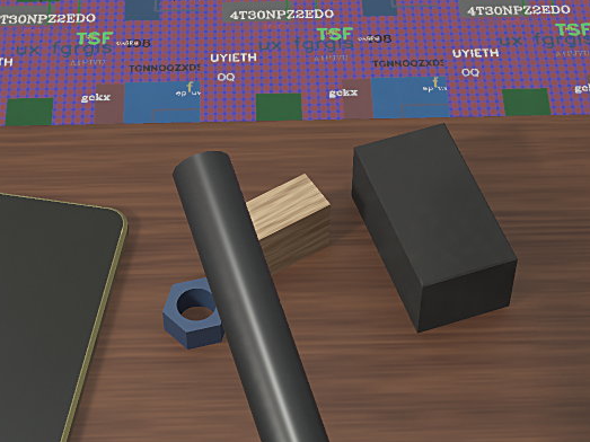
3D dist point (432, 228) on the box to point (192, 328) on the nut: 11 centimeters
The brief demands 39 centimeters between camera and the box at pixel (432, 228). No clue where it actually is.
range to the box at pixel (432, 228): 73 centimeters
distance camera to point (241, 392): 72 centimeters
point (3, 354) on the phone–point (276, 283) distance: 12 centimeters
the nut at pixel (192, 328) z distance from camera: 73 centimeters
